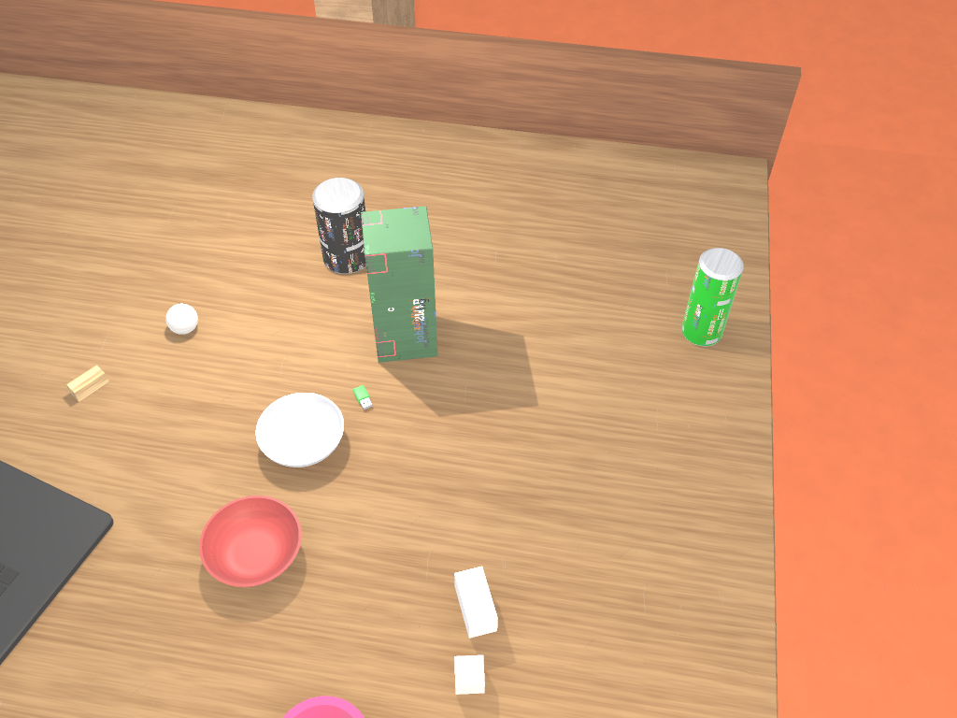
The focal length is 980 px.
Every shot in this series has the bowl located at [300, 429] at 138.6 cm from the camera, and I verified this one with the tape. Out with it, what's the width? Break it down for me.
Depth ≈ 138.6 cm (from the question)
Endpoints: (256, 430), (343, 430)
Apparent size = 343 - 256 = 87 px
True size = depth · apparent size / focal length = 138.6 · 87 / 980 = 12.3 cm
